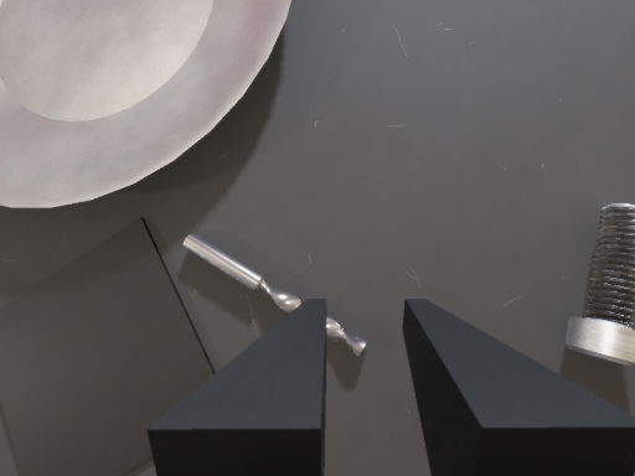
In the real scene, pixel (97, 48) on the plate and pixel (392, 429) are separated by 26 cm, point to point.
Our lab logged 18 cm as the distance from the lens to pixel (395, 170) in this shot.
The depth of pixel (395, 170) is 18 cm.
